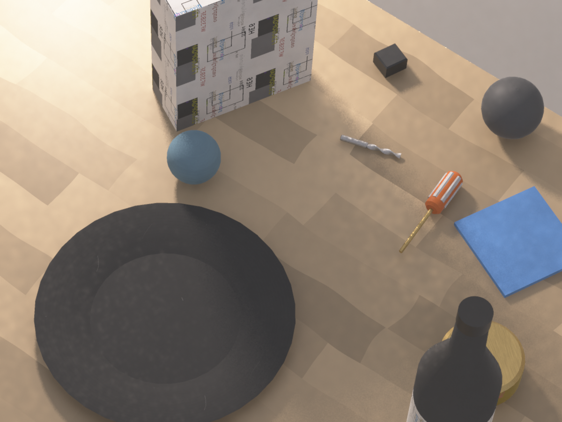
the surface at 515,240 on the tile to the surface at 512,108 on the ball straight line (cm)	14
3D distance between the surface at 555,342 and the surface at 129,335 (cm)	43
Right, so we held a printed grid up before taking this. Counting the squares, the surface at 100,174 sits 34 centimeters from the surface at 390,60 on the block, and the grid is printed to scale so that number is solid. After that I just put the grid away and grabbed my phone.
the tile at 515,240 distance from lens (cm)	200
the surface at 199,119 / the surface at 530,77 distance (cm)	60
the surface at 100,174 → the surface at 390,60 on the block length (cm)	34
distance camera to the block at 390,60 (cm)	210
